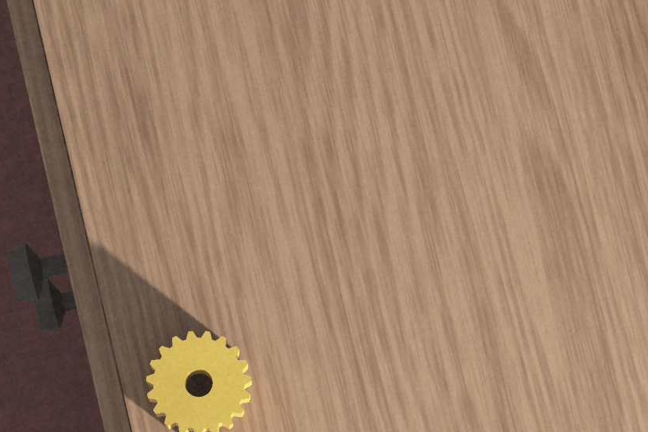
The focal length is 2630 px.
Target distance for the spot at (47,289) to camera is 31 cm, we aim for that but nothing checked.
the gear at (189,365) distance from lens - 113.8 cm
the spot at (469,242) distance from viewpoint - 117 cm
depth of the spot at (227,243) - 116.7 cm
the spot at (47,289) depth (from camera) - 136 cm
